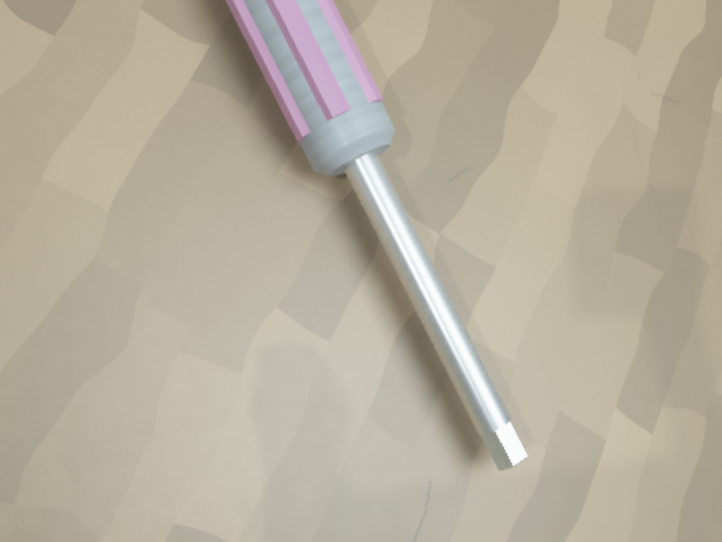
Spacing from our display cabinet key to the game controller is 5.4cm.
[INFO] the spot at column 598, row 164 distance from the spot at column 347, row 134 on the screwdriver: 8.7cm
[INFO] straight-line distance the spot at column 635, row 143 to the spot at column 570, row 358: 7cm
